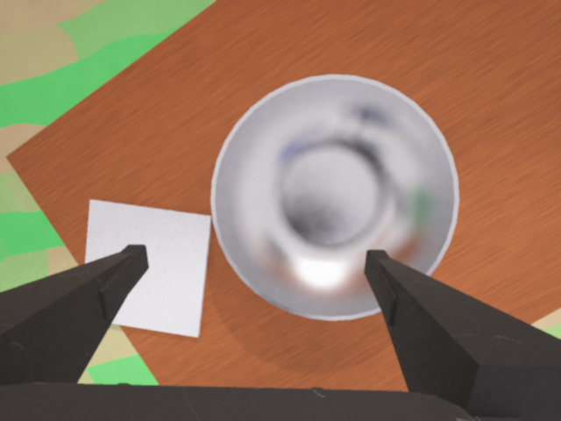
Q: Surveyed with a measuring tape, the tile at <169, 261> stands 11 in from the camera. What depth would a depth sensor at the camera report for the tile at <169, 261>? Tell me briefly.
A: 11 in.
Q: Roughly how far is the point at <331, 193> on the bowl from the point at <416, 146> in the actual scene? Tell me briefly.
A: 2.9 in
